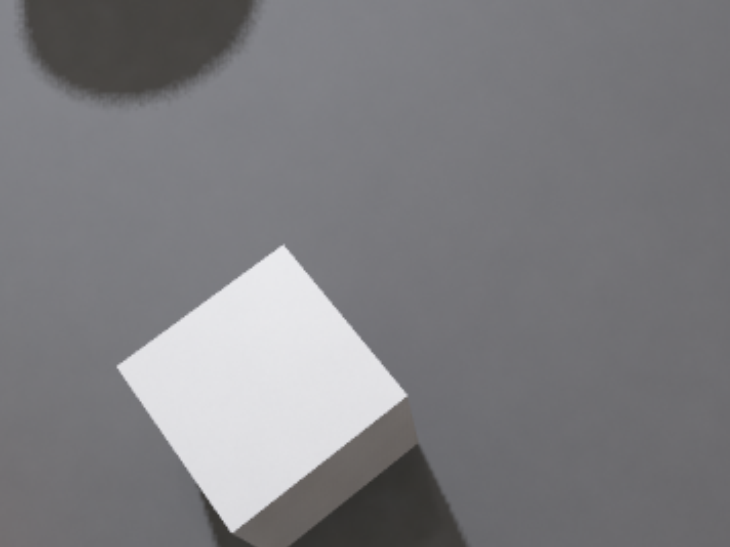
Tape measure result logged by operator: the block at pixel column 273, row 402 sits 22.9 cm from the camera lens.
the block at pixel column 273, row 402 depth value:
22.9 cm
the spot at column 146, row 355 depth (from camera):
23.7 cm
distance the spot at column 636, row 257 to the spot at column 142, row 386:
15.2 cm
